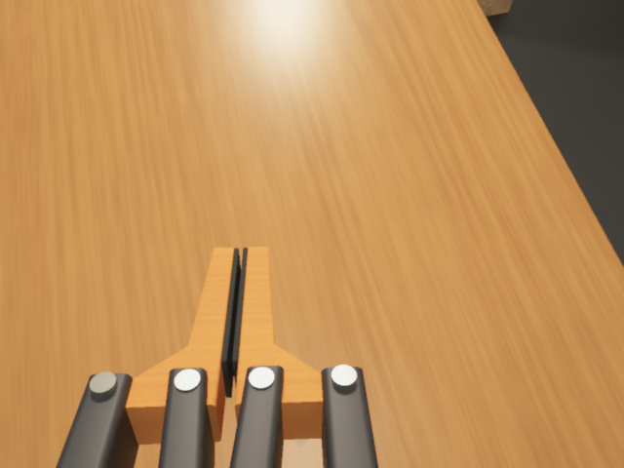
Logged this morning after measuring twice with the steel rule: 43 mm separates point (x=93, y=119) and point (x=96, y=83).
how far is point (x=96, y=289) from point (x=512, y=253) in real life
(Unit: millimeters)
approximately 328 mm
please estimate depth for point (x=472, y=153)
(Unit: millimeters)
approximately 465 mm
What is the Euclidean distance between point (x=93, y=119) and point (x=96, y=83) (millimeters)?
43 mm
